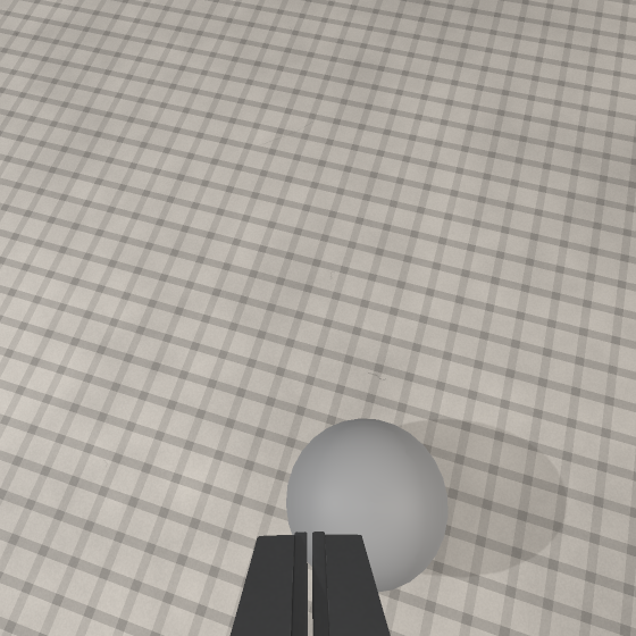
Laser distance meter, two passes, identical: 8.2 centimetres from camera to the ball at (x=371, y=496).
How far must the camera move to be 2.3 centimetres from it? Going by the figure you gave, it's 5.9 centimetres.
